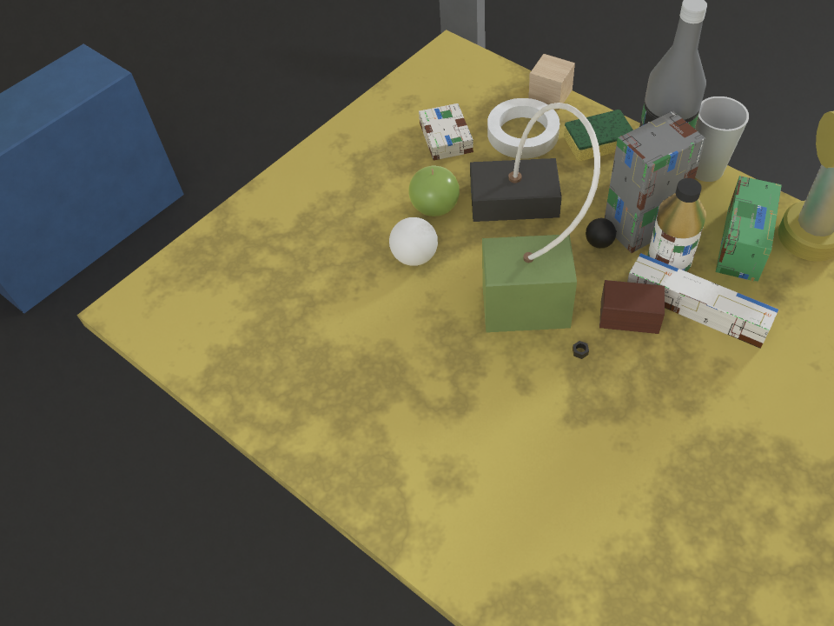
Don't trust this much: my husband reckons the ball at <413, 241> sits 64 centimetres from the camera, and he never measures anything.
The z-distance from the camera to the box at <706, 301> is 107 centimetres.
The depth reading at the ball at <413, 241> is 111 centimetres.
